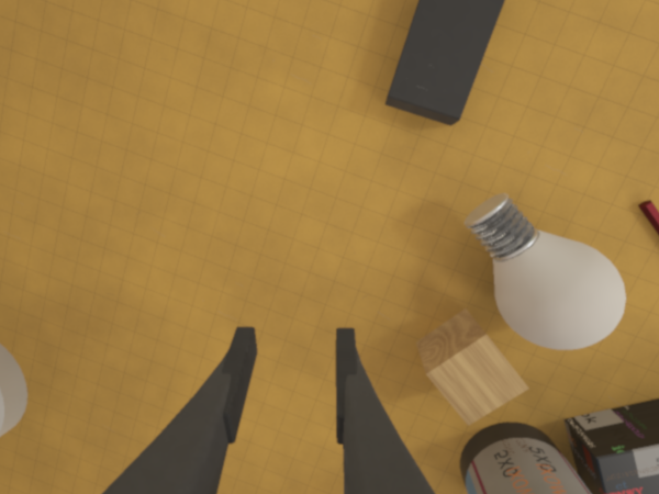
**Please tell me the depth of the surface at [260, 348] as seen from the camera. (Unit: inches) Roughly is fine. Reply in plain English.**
Depth: 9 inches.

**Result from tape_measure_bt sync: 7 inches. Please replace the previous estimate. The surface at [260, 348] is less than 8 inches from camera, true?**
yes

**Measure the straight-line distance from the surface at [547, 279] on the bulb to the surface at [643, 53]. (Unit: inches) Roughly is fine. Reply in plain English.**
Straight line: 4 inches.

